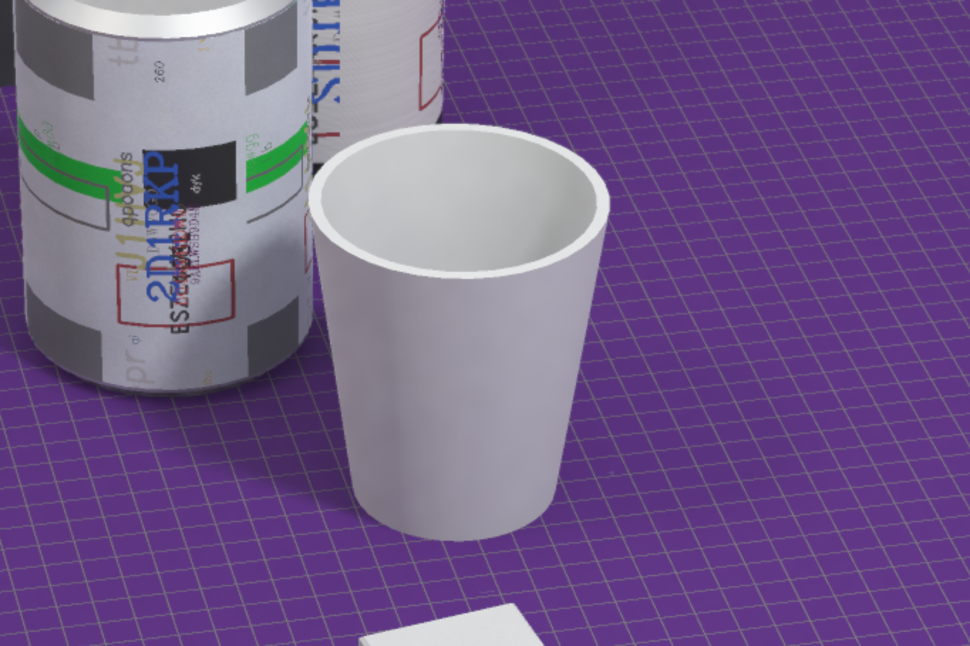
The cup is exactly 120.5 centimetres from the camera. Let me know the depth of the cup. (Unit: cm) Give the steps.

Depth ≈ 120.5 cm (given)
So the depth is 120.5 cm.
